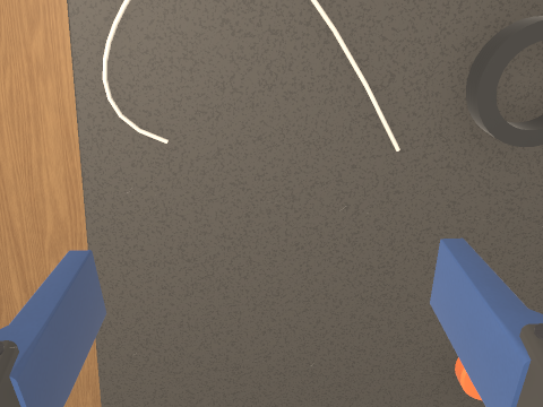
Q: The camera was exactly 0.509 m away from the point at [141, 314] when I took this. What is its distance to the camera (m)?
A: Depth: 0.509 m.
